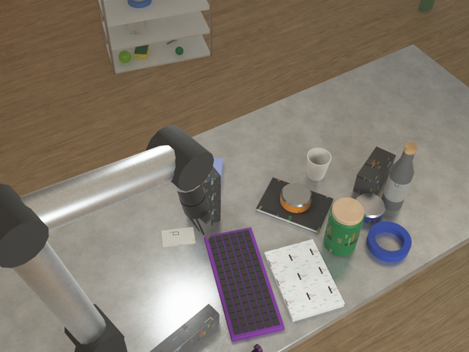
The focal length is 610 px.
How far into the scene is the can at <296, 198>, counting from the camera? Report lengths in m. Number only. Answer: 1.65
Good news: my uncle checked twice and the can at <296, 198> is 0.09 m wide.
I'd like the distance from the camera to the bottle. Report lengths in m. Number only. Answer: 1.74
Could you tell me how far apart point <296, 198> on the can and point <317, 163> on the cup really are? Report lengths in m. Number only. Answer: 0.18
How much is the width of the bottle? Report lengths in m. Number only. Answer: 0.06
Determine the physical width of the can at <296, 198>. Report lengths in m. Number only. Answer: 0.09
